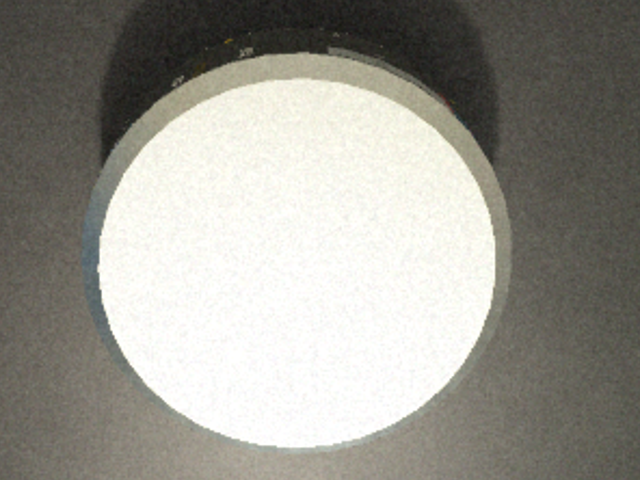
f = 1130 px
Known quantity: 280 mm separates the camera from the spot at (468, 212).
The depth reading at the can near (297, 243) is 282 mm.
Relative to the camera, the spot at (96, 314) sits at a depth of 291 mm.
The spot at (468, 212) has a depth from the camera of 280 mm.
